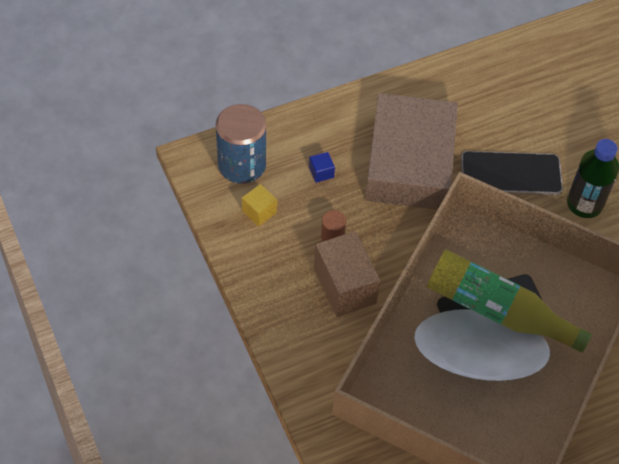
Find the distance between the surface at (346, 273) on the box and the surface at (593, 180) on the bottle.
0.39 meters.

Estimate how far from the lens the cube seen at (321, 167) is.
1.91 meters.

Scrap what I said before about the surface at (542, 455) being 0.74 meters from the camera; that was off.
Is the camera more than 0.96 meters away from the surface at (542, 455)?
Yes.

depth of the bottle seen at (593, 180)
1.83 meters.

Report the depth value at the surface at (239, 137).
1.83 meters.

